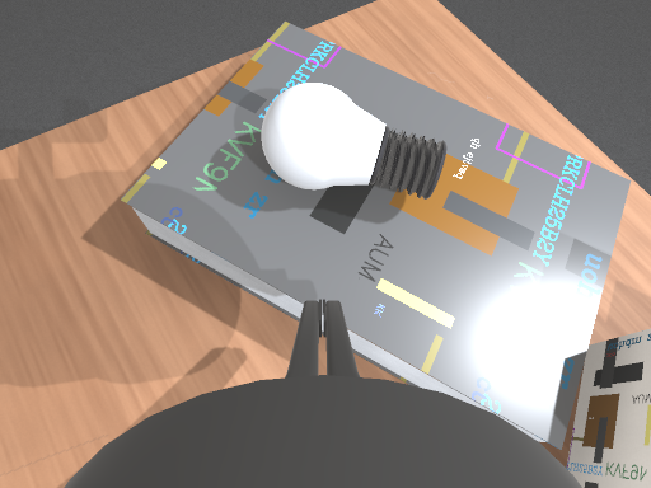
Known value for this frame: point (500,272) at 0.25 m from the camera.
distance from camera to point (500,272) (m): 0.25
